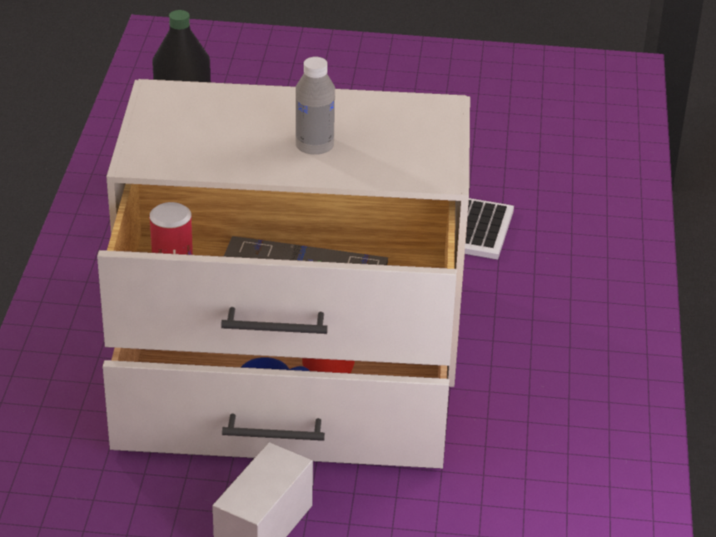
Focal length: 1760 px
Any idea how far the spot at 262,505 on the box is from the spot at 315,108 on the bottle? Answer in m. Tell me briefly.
About 0.52 m apart.
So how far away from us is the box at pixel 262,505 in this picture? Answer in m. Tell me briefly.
2.15 m.
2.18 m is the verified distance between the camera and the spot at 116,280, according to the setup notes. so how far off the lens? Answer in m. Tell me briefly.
Based on your figure, 2.18 m.
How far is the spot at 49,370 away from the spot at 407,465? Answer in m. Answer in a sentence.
I get 0.53 m.
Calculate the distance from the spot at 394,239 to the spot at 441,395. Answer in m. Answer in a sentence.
I get 0.28 m.
